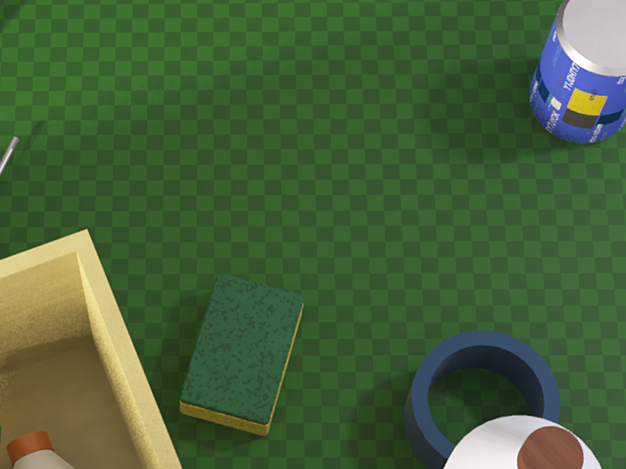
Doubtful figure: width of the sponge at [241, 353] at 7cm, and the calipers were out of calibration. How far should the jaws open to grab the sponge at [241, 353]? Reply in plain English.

It's about 6.3cm across.

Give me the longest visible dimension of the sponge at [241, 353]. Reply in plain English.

Approximately 10cm.

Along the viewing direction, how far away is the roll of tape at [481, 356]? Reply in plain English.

About 114.7cm.

